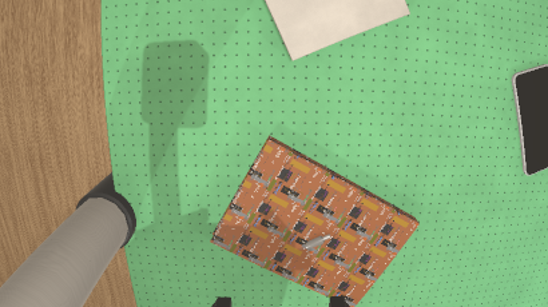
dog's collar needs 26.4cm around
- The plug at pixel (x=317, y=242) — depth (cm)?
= 47.8
